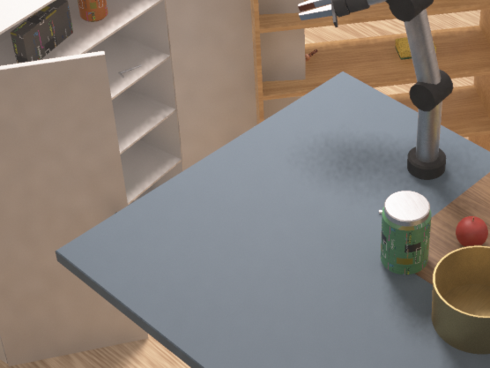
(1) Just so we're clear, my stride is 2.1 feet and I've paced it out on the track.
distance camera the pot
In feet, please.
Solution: 6.8
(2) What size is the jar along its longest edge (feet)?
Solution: 0.5
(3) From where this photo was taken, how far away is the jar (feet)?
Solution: 6.7
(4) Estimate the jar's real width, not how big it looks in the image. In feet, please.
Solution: 0.3
